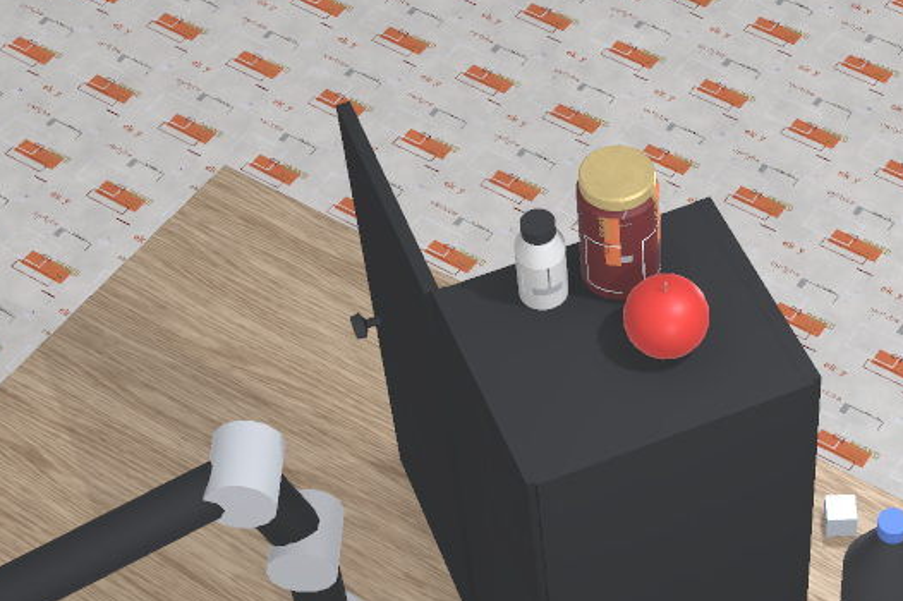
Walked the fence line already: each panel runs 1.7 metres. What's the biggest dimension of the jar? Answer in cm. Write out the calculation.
Depth ≈ 192.3 cm
Edges: (615, 146), (621, 299)
Size in pixels = √((621 - 615)² + (299 - 146)²) = 153 px
Focal length ≈ 2270 px
Real size = depth · size in pixels / focal length = 192.3 · 153 / 2270 = 13.0 cm
